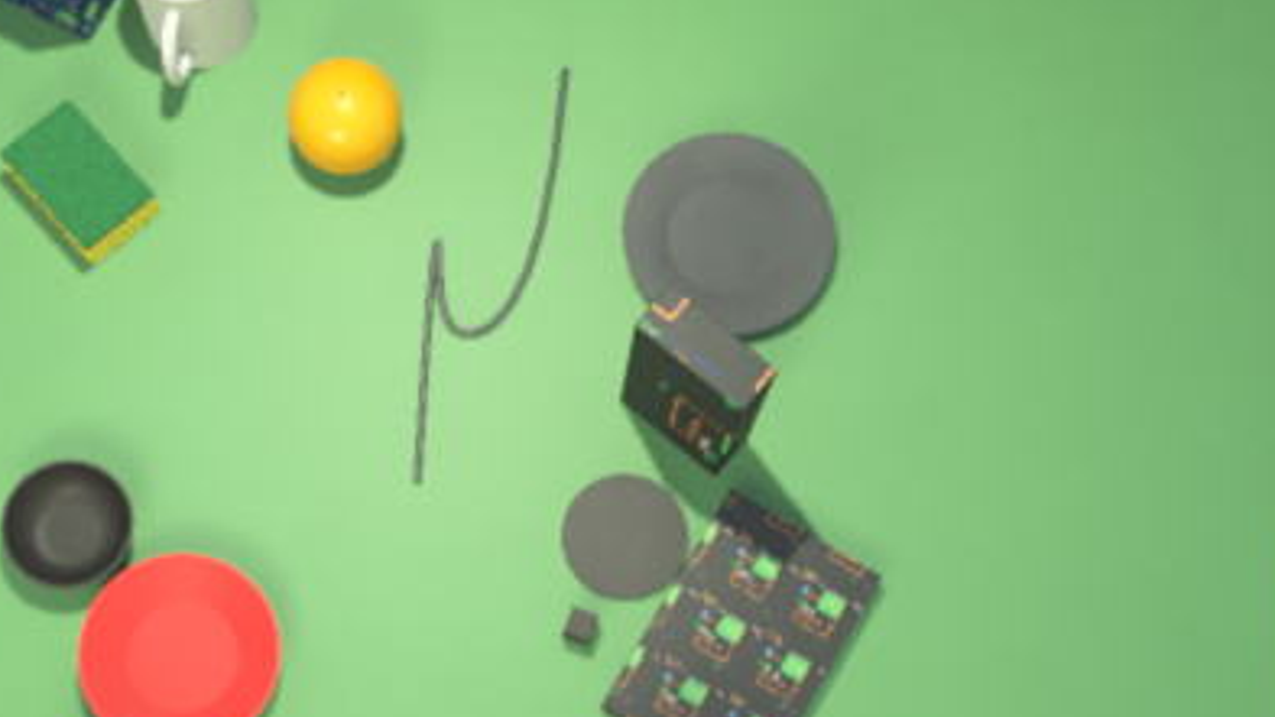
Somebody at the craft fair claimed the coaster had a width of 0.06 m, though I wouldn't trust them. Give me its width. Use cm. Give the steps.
Depth: about 151.8 cm
Opposite edges: (562, 536), (686, 536)
Span in the image = 686 - 562 = 124 px
Focal length: about 2130 px
True span = depth * span in the image / focal length = 151.8 * 124 / 2130 = 8.8 cm
